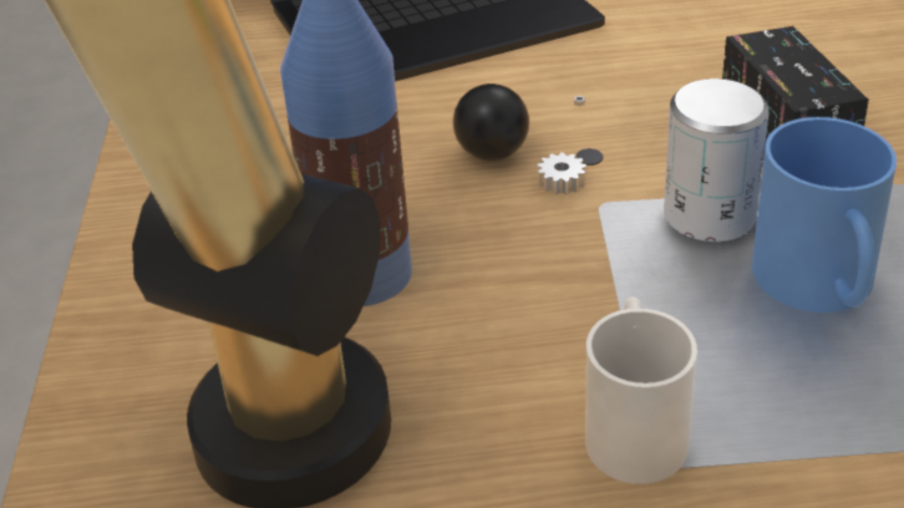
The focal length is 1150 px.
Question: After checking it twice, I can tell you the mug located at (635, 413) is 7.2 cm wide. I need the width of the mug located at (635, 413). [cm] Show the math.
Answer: Physical size ~ 7.2 cm, as given
So the width is 7.2 cm.
